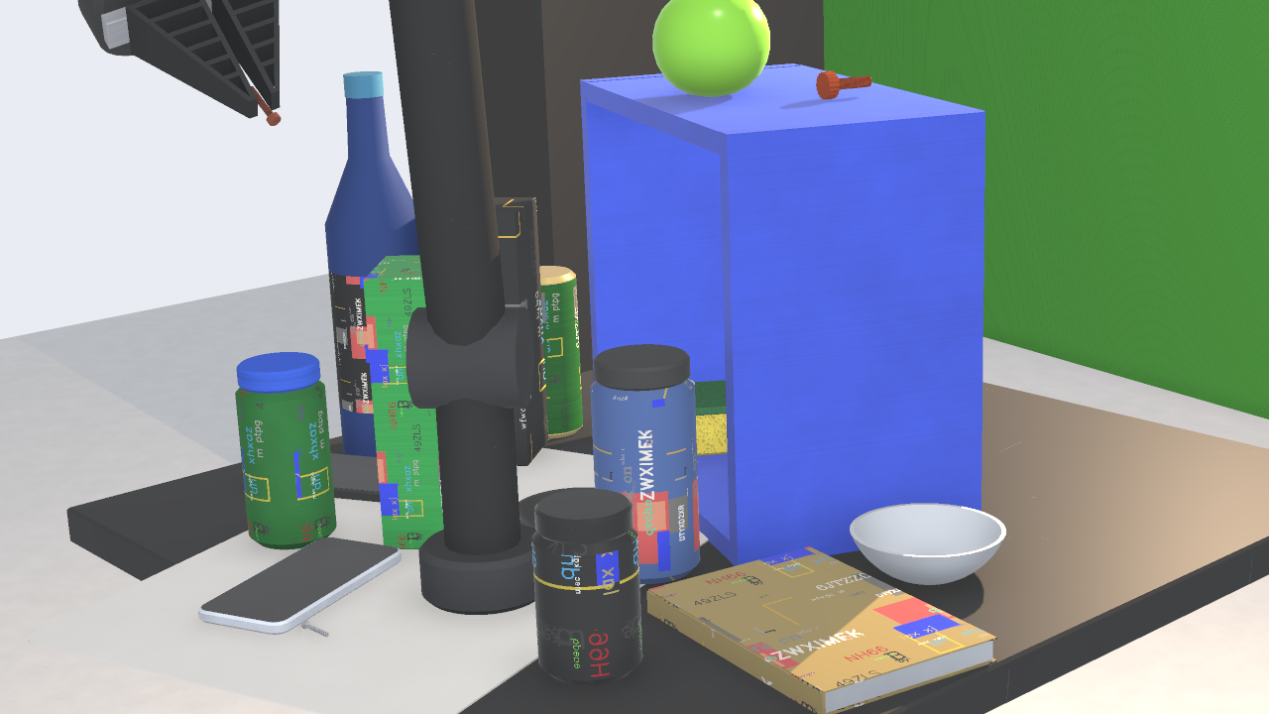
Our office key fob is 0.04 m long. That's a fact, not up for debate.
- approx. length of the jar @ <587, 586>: 0.11 m
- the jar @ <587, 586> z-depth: 1.08 m
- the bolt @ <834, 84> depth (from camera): 1.32 m
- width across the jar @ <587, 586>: 0.06 m
